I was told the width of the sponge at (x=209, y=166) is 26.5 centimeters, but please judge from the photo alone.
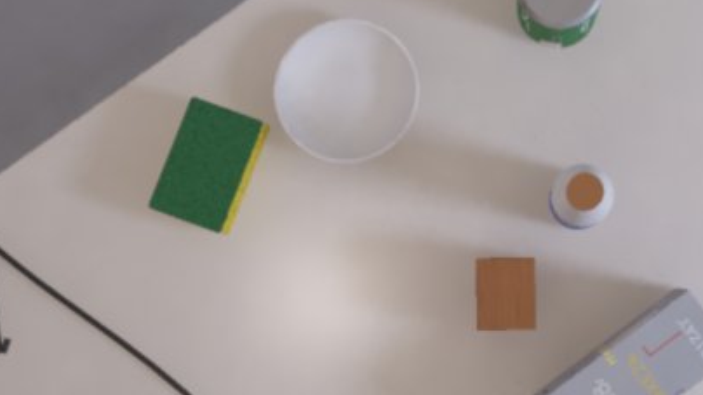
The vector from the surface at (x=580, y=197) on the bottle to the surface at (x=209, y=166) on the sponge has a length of 34.4 centimeters.
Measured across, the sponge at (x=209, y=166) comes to 7.3 centimeters.
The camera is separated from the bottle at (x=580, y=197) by 104.2 centimeters.
